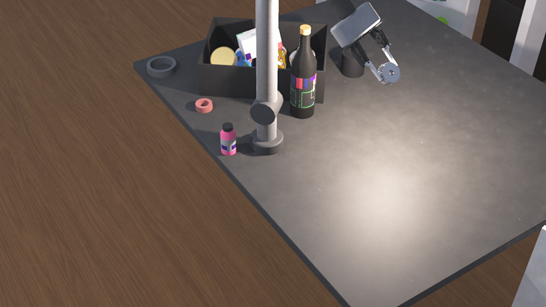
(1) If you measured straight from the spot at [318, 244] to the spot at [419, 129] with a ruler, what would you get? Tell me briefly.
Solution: They're about 0.57 m apart.
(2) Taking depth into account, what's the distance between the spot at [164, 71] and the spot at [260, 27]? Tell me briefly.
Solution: That's roughly 0.63 m.
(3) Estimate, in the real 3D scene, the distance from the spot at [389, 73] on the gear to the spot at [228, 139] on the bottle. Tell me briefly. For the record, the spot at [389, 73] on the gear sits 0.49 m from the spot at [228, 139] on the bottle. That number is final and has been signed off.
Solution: 0.49 m
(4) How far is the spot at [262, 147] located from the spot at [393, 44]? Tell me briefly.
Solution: It comes to 0.76 m.
